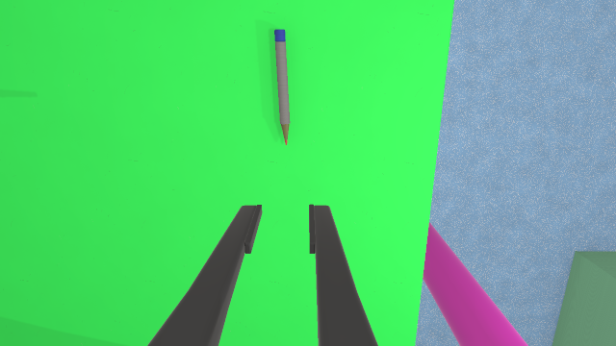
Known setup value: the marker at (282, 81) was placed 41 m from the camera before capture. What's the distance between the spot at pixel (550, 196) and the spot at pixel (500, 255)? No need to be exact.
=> About 27 centimeters
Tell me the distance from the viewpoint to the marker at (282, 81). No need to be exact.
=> I think there's been a mix-up: it looks like 41 centimeters, not 41 m.
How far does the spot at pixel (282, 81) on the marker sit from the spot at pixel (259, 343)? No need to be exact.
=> About 38 centimeters
